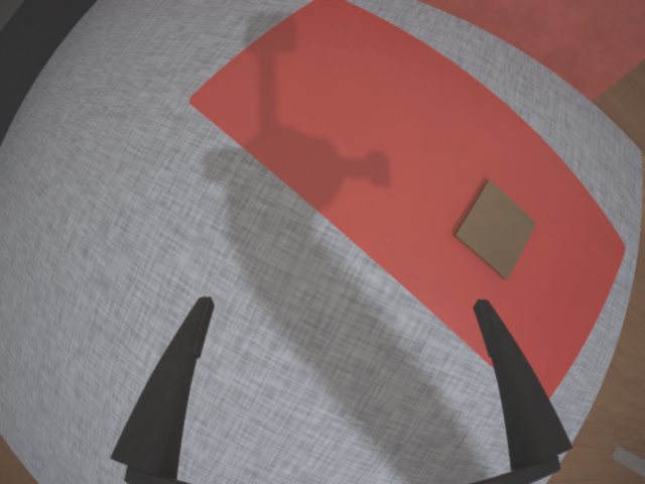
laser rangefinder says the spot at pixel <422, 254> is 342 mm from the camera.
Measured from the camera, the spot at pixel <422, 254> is 342 mm away.
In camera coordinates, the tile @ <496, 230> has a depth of 331 mm.
